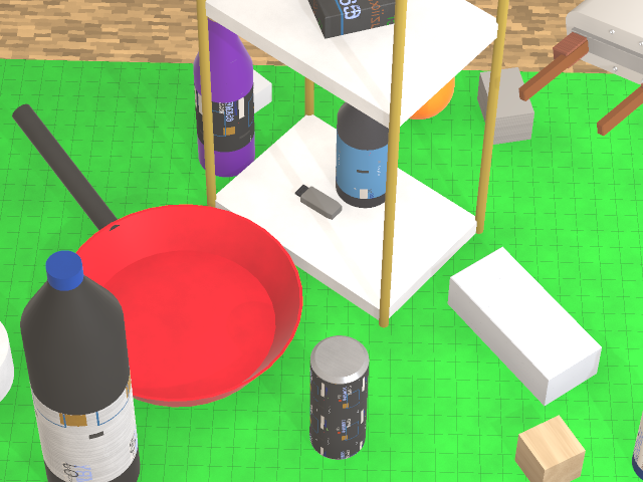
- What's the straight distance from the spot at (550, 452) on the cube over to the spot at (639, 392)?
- roughly 15 centimetres
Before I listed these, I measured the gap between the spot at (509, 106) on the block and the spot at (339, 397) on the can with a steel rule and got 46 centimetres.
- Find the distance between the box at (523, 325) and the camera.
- roughly 199 centimetres
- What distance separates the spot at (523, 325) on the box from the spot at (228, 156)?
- roughly 37 centimetres
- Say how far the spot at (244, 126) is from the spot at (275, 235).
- roughly 12 centimetres
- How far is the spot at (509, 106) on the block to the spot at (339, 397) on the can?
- 46 centimetres
